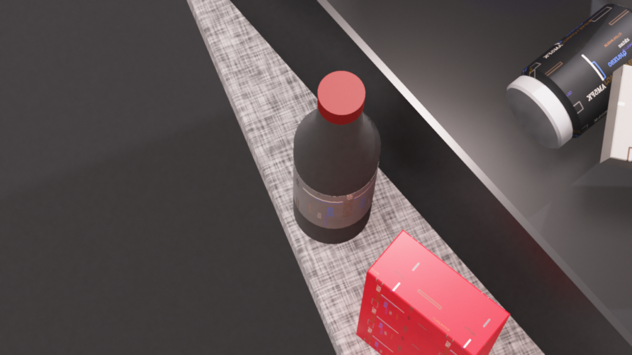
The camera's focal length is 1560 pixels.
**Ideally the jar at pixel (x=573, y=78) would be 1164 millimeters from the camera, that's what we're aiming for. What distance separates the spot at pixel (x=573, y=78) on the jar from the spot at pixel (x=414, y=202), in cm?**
Approximately 15.2 centimetres.

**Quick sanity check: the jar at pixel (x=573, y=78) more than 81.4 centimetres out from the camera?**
yes

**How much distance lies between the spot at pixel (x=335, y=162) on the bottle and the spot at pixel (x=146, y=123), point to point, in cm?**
My estimate is 99.9 centimetres.

